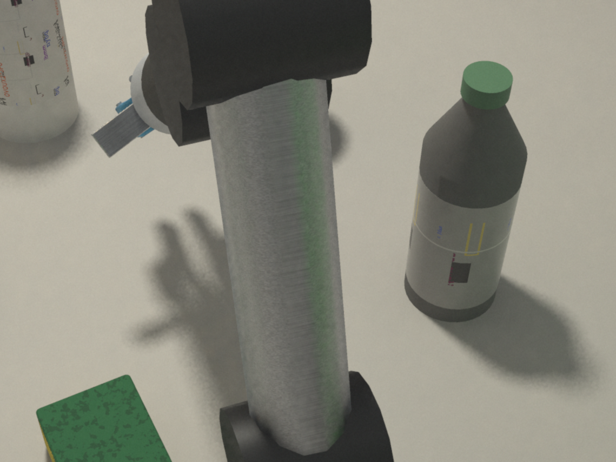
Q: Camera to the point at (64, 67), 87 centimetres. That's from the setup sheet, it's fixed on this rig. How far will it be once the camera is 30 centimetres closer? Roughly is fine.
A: 57 centimetres
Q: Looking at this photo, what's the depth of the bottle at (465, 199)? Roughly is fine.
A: 69 centimetres
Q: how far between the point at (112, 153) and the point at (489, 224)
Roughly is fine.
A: 25 centimetres
